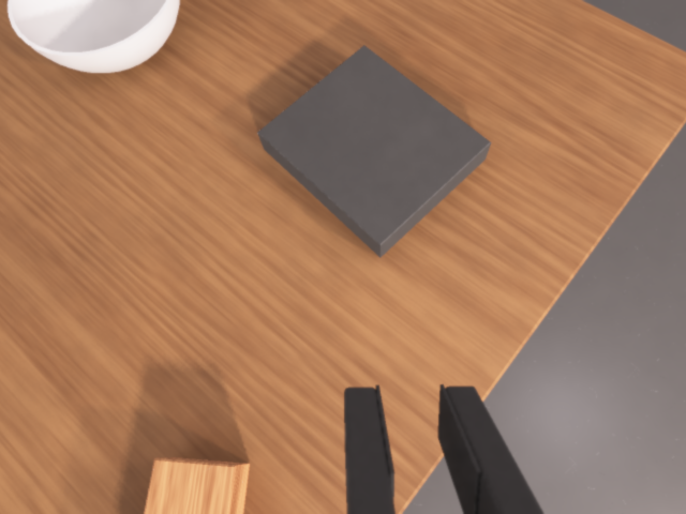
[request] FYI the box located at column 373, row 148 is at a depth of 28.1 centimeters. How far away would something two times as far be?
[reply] 56.2 centimeters
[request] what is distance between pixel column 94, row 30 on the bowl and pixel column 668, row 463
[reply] about 92.6 centimeters
